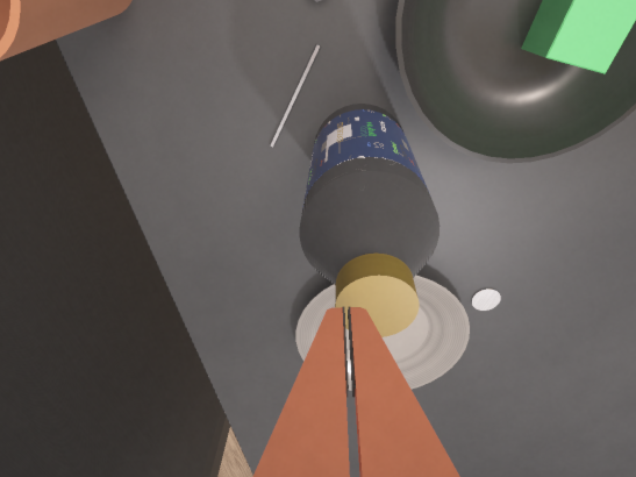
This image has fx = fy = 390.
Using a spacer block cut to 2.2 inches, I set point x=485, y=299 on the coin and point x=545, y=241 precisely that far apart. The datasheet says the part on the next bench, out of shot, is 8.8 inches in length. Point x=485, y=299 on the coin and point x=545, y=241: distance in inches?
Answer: 2.2 inches, as you mentioned.
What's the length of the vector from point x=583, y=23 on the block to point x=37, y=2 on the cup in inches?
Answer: It comes to 7.4 inches.
